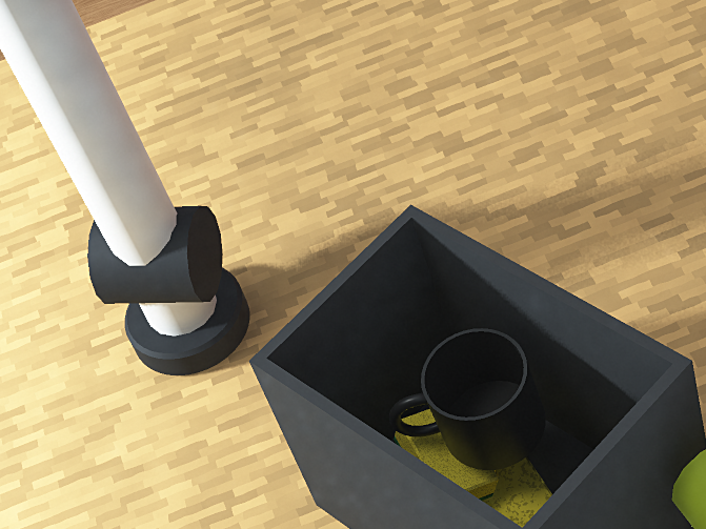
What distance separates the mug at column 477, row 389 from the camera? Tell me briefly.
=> Depth: 1.6 m.
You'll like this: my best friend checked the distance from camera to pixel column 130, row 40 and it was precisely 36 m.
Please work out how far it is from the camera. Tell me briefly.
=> About 2.2 m, going by the photo. Is 36 m a typo?
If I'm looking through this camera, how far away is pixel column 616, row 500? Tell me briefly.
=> 1.4 m.
